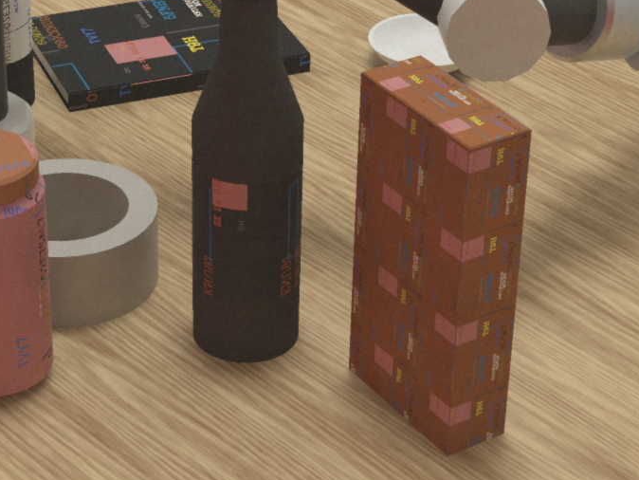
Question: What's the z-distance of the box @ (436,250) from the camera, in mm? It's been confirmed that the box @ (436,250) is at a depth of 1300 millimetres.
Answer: 1300 millimetres

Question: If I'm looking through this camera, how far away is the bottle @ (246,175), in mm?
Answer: ~1363 millimetres

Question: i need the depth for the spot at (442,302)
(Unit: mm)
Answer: ~1311 millimetres

